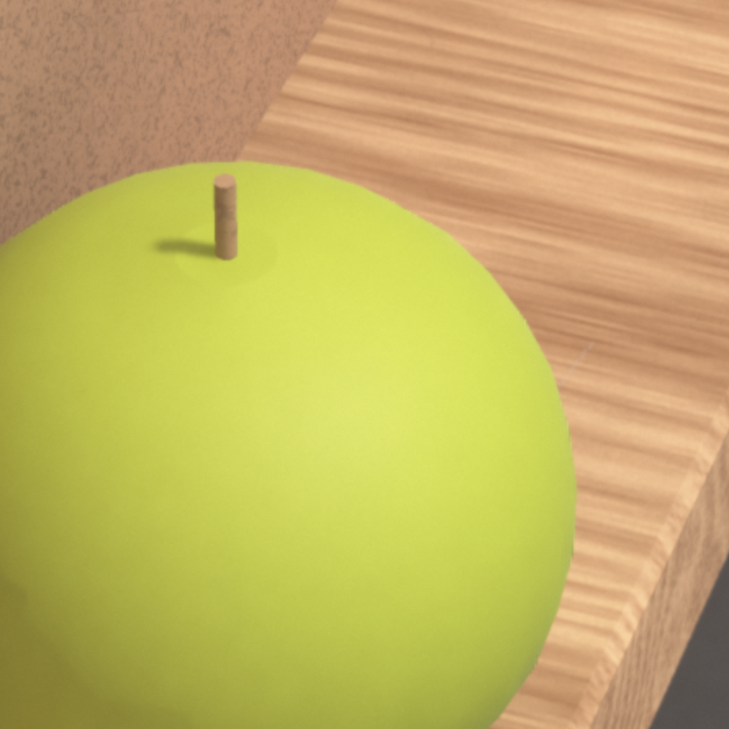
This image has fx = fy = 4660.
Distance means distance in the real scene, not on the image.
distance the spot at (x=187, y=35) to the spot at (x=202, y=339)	11.7cm
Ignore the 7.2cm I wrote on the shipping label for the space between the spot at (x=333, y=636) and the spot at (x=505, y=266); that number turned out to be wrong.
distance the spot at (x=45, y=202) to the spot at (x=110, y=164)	2.2cm
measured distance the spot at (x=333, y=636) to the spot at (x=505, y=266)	13.6cm
